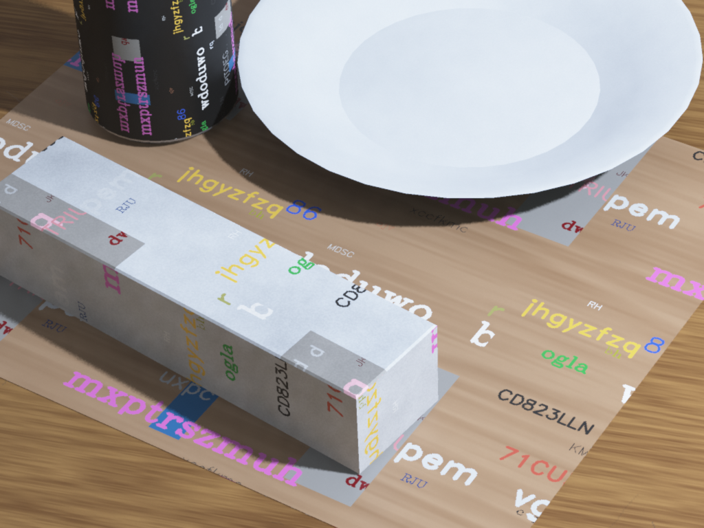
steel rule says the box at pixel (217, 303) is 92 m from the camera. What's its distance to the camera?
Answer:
About 92.1 cm, going by the photo. Is 92 m a typo?
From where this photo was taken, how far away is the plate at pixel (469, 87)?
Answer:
107.3 cm.
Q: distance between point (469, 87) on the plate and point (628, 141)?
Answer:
8.7 cm.
